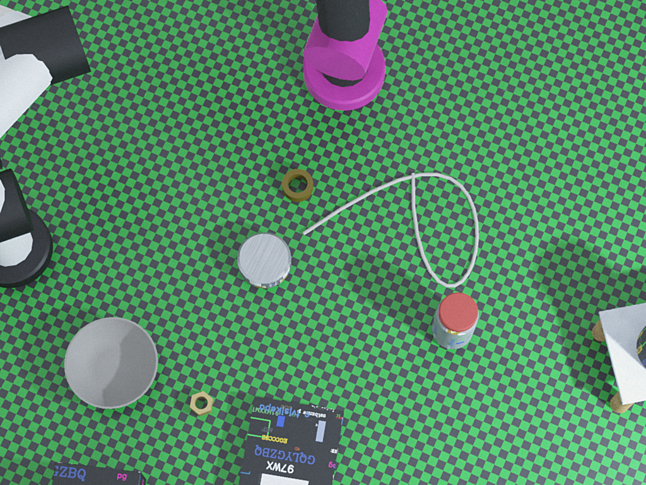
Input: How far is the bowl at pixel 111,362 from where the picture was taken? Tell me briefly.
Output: Depth: 233 centimetres.
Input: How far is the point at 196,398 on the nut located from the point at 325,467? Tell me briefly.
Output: 23 centimetres or so.
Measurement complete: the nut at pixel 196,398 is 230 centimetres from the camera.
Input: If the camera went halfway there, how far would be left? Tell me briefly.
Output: It works out to 115 centimetres.
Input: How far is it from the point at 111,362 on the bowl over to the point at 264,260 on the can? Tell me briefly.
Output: I get 29 centimetres.
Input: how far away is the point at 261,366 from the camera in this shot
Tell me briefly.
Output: That's 233 centimetres.
